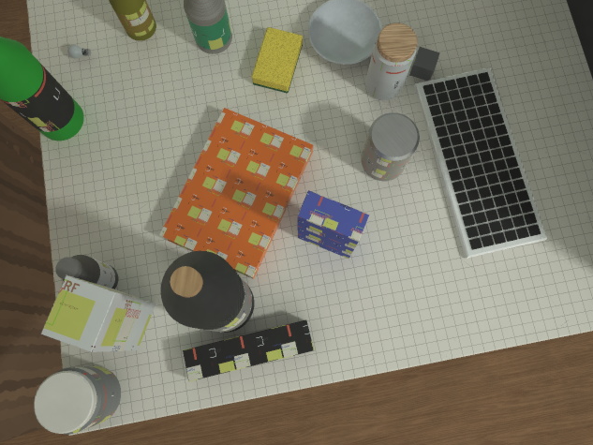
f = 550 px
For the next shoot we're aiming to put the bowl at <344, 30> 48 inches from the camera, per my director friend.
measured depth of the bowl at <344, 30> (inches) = 37.5
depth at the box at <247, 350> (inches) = 31.6
